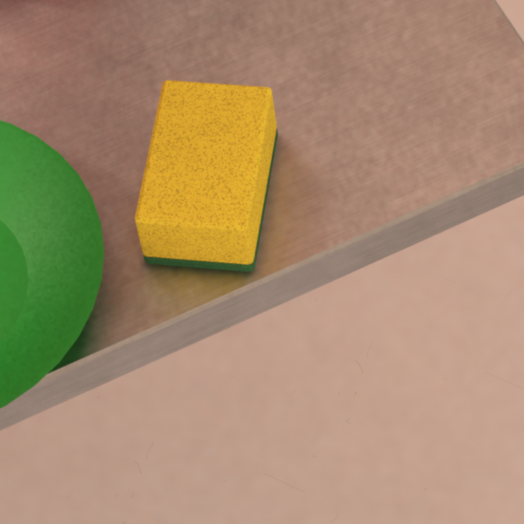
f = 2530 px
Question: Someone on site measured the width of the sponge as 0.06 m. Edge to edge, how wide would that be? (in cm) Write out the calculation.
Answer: True size = 6.0 cm (your figure)
So the width is 6.0 cm.
